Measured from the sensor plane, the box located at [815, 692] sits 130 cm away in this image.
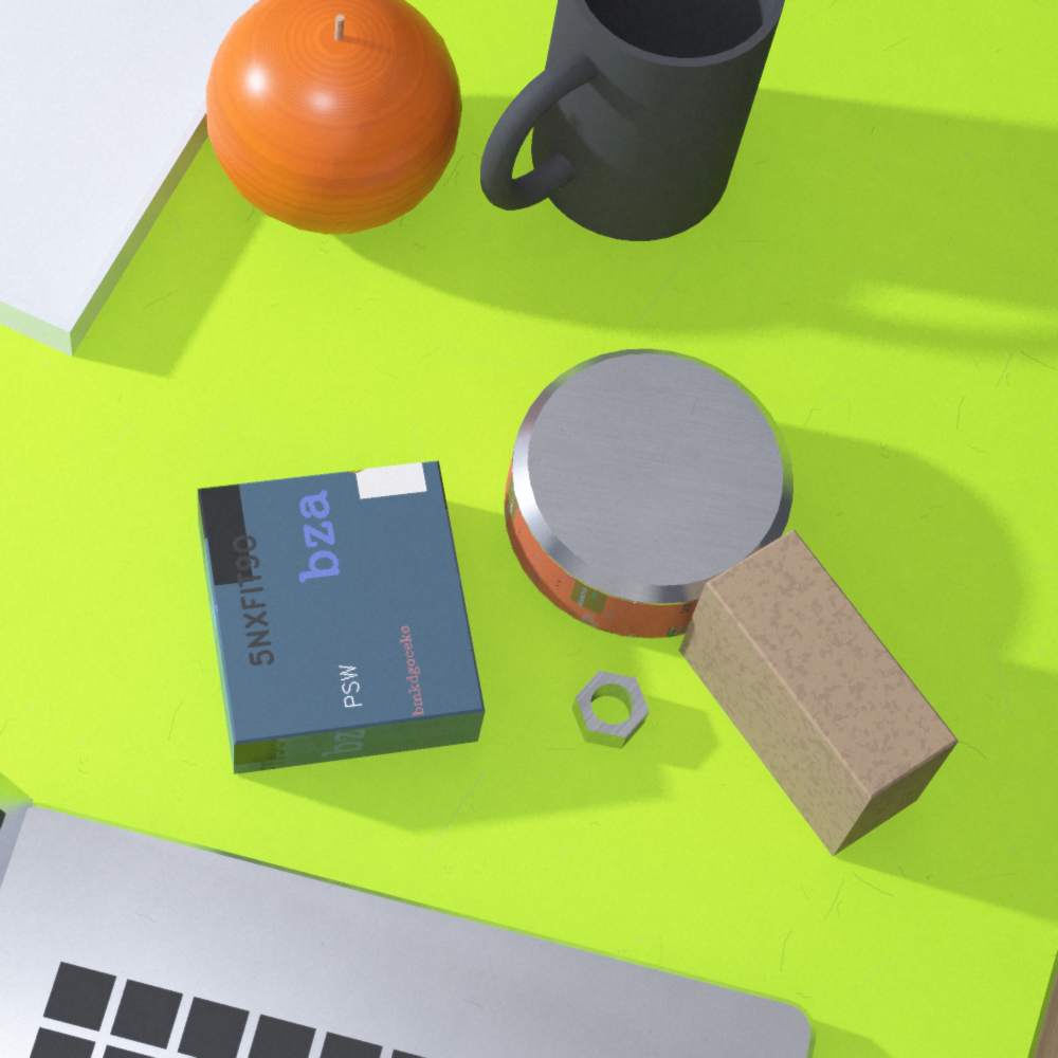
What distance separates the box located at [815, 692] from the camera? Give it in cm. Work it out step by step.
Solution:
Depth = 130.0 cm (given)
No estimate is needed, so the answer is 130.0 cm.
